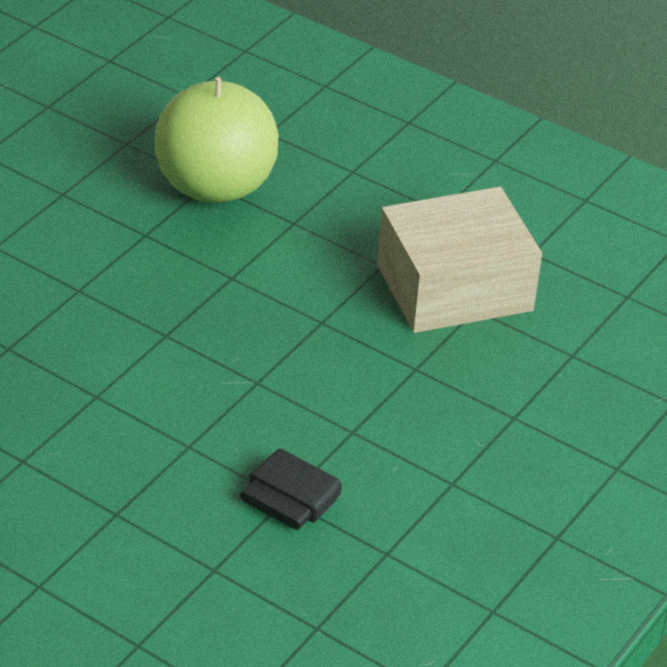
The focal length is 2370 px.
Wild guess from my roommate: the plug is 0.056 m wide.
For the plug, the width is 0.036 m.
